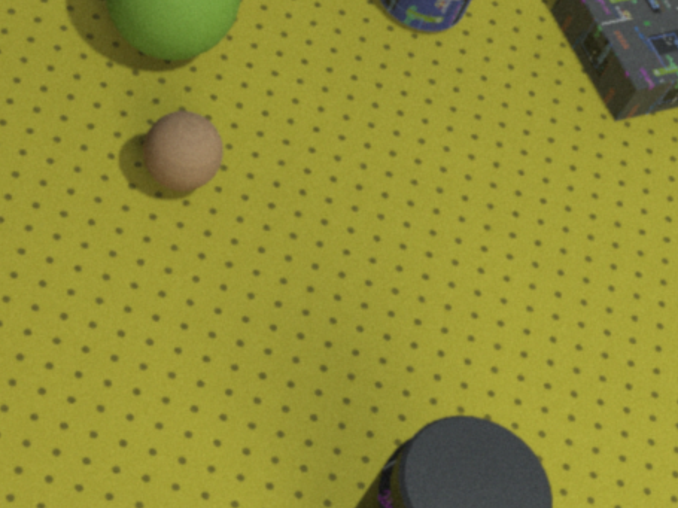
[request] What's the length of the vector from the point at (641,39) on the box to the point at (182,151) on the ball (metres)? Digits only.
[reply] 0.288
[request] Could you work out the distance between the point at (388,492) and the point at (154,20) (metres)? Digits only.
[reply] 0.303
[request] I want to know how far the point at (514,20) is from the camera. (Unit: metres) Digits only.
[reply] 1.097
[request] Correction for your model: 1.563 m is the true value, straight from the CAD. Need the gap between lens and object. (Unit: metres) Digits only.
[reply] 1.563
